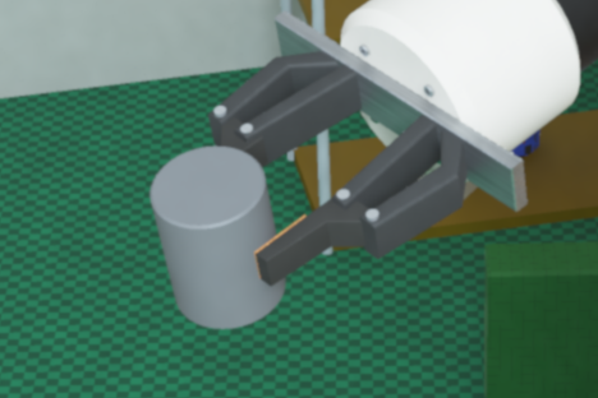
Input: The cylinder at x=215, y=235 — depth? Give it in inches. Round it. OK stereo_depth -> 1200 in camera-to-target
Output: That 1200 in doesn't fit this picture. I'd estimate 34 in.
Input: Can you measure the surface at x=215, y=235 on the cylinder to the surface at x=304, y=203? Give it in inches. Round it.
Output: About 93 in
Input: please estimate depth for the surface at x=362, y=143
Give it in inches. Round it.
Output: About 130 in
